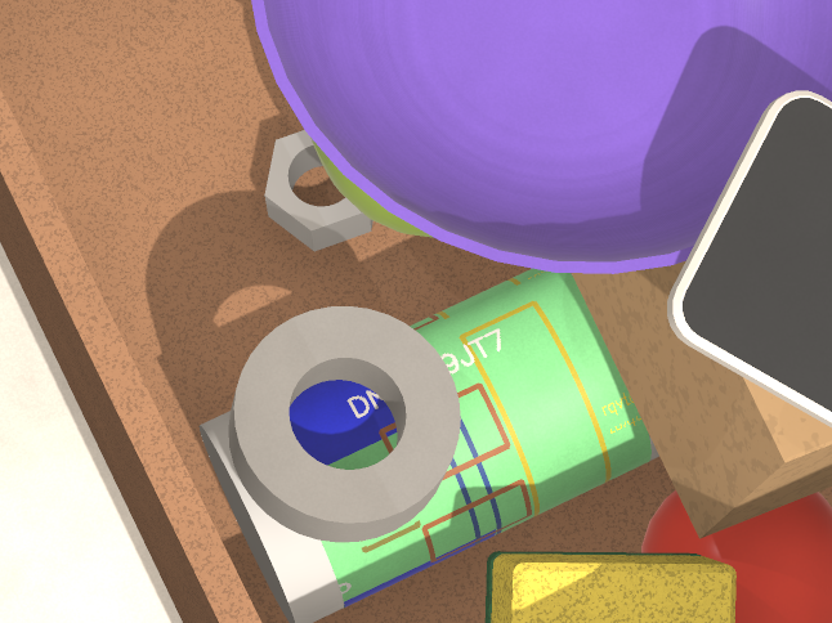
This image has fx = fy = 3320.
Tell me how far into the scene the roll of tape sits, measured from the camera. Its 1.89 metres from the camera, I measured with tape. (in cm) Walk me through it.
Depth = 189.0 cm (given)
Answer: 189.0 cm
